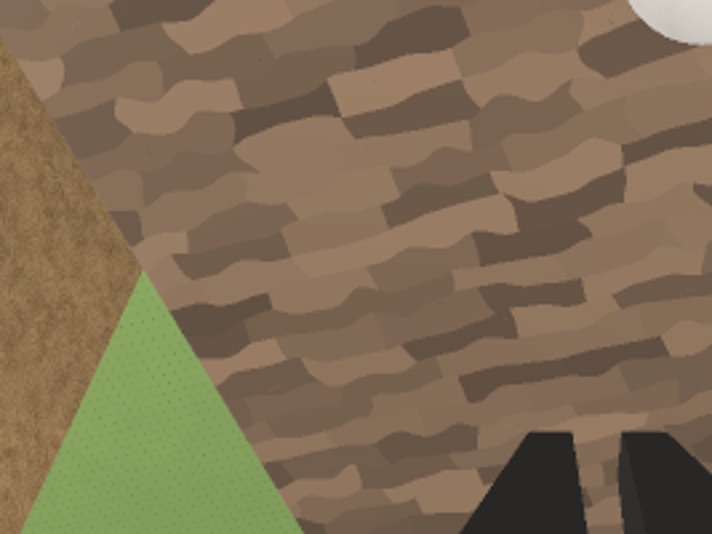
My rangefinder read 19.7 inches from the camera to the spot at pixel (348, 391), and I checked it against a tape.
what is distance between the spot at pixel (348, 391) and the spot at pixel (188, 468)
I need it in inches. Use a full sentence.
The spot at pixel (348, 391) and the spot at pixel (188, 468) are 43.1 inches apart.

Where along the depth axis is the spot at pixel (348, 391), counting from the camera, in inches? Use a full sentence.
In camera coordinates, the spot at pixel (348, 391) has a depth of 19.7 inches.

